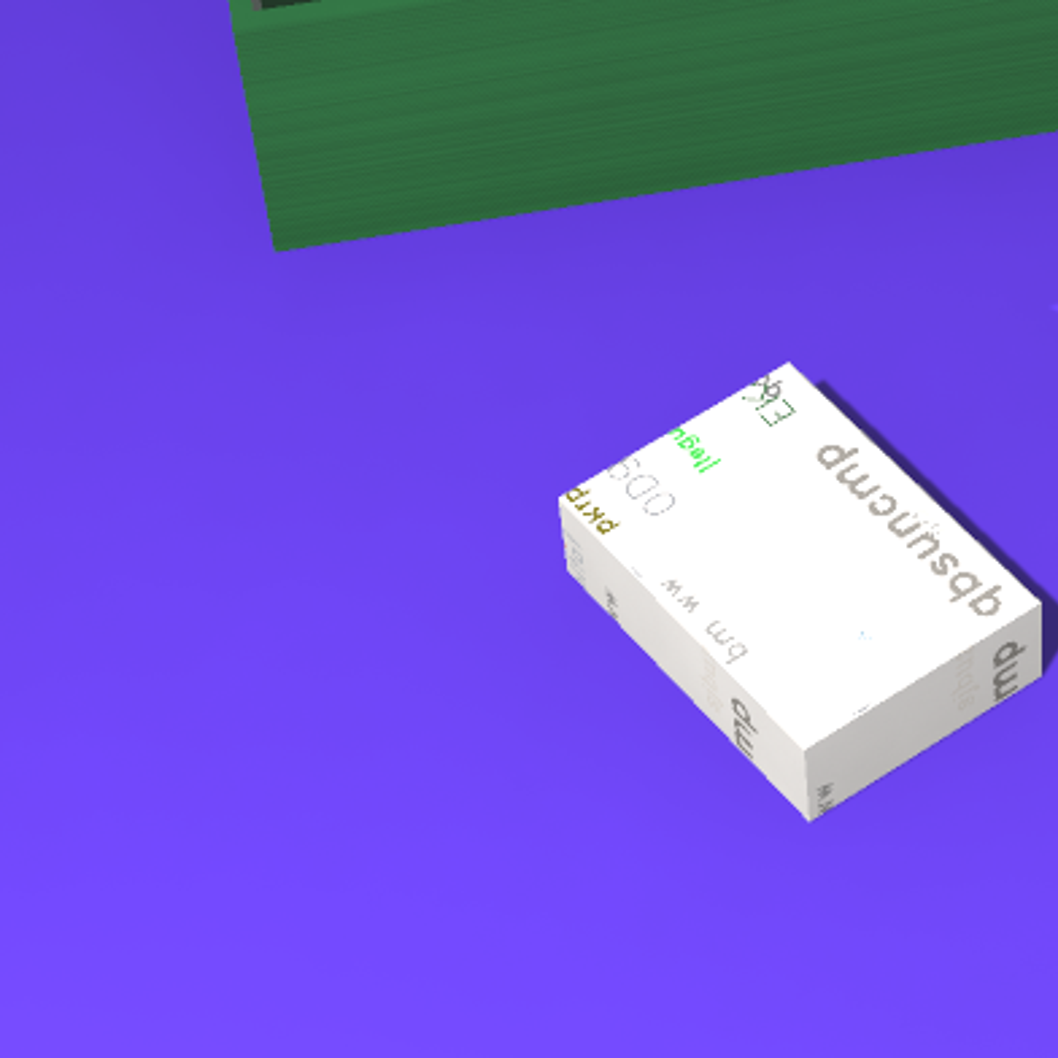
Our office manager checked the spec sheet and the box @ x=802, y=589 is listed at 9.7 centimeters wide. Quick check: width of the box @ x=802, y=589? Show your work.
Real size = 9.7 cm (given)
There's nothing to calculate: the width is 9.7 cm.
